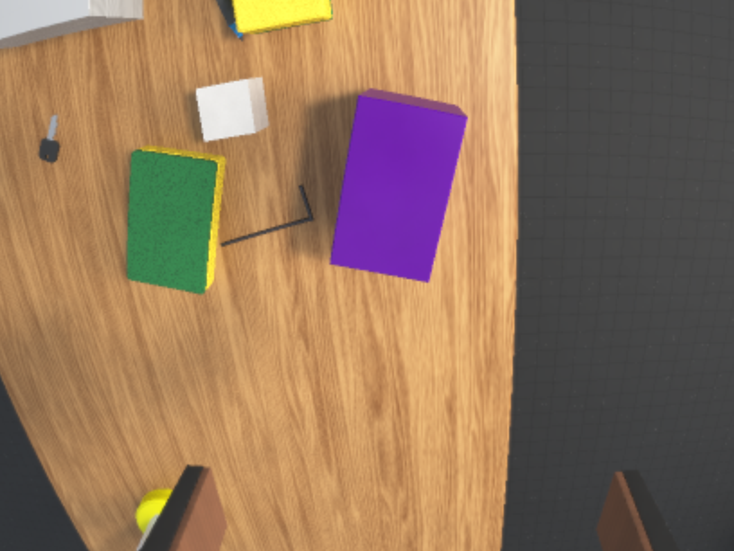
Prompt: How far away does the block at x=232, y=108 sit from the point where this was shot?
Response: approx. 0.356 metres

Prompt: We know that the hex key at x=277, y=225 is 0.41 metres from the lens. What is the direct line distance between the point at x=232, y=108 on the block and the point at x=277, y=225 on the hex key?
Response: approx. 0.098 metres

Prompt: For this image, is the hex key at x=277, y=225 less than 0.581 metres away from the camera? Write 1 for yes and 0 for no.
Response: 1

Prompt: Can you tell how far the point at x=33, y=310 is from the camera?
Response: approx. 0.458 metres

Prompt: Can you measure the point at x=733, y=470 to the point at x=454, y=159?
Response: approx. 1.501 metres

